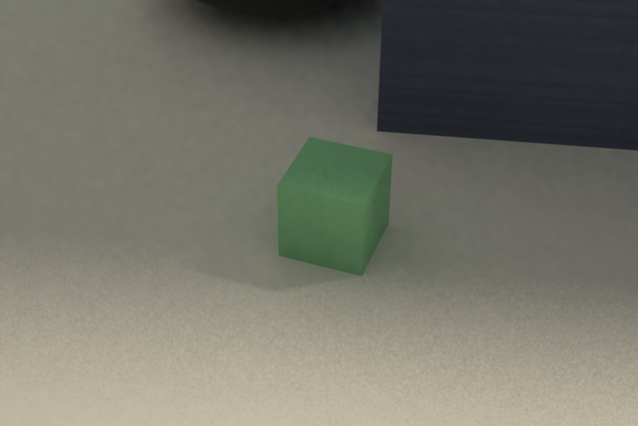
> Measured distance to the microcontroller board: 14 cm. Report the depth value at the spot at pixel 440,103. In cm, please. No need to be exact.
Roughly 38 cm.
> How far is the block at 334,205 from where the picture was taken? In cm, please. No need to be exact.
Roughly 31 cm.
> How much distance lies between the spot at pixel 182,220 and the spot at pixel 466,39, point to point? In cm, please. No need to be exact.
Roughly 11 cm.
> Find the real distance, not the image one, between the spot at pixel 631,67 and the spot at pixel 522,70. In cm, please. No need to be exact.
Roughly 4 cm.
